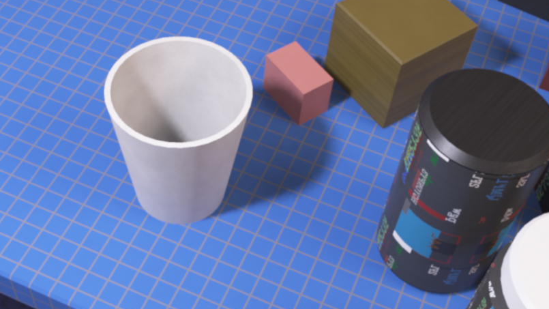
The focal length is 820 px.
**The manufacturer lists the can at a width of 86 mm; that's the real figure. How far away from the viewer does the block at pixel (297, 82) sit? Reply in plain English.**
The camera sees the block at pixel (297, 82) at a depth of 693 mm.

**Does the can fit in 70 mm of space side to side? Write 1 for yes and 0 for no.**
0

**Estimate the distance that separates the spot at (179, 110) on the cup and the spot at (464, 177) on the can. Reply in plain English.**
The Euclidean distance from the spot at (179, 110) on the cup to the spot at (464, 177) on the can measures 243 mm.

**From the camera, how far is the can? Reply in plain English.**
The depth of the can is 506 mm.

